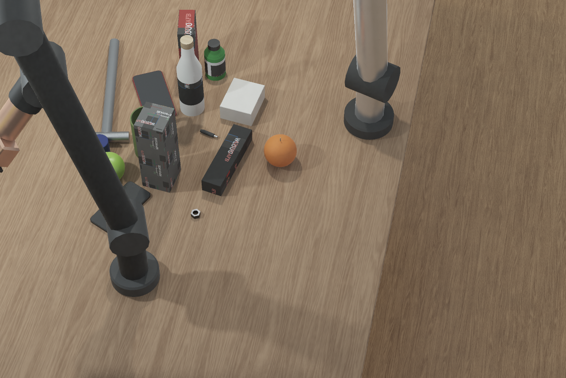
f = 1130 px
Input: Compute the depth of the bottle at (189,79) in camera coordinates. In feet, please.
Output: Roughly 8.7 feet.
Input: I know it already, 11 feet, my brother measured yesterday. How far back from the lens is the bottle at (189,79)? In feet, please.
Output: 11 feet.
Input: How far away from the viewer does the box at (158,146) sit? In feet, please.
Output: Roughly 10.3 feet.
